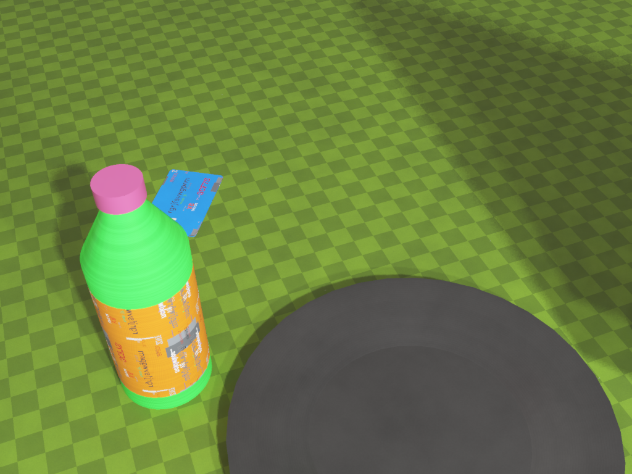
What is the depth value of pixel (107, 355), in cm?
approx. 56.9 centimeters
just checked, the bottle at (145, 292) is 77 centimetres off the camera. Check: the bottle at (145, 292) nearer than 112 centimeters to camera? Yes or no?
yes
